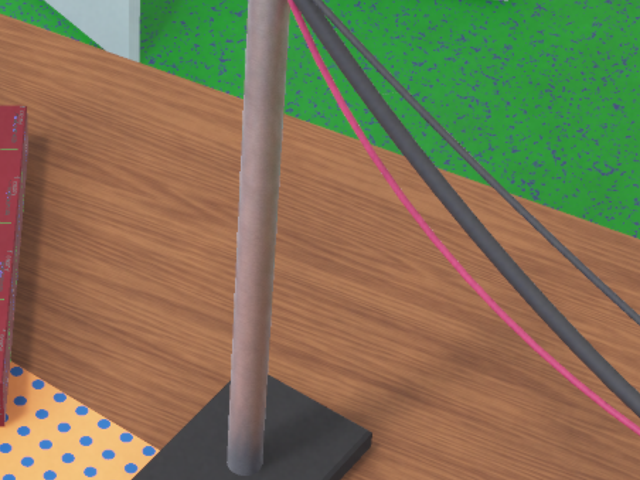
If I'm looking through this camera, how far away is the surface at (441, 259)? 152.7cm.
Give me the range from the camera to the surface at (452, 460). 142.4cm.
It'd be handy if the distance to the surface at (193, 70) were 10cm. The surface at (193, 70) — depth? 273.1cm.
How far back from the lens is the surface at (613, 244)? 154.3cm.
